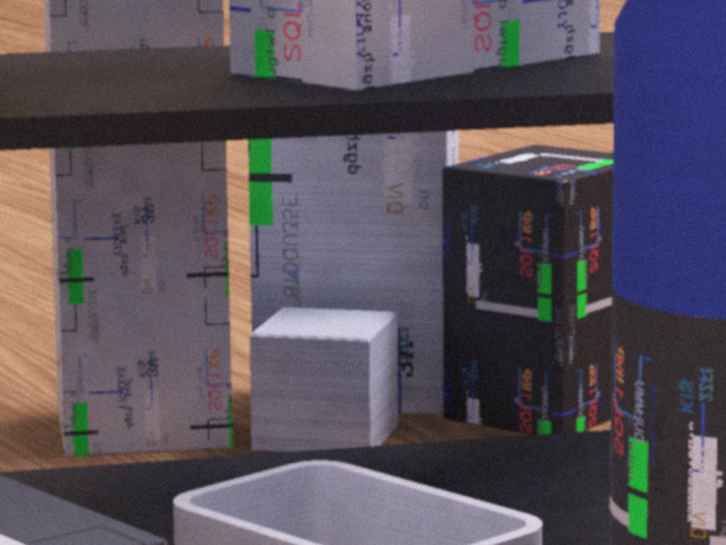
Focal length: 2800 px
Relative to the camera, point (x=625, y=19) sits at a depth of 0.79 m.
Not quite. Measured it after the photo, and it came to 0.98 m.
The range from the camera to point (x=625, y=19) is 0.98 m.
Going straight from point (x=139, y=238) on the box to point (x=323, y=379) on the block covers 0.12 m.
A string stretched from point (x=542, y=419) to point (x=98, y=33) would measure 0.32 m.
